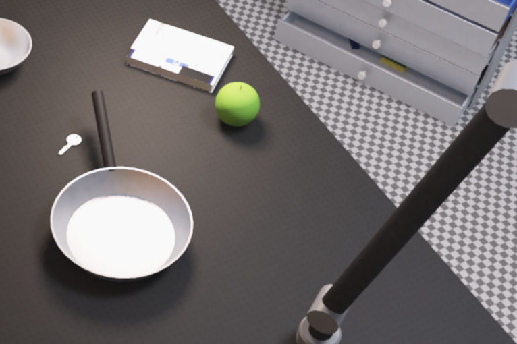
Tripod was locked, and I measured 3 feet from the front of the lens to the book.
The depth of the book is 3 feet.
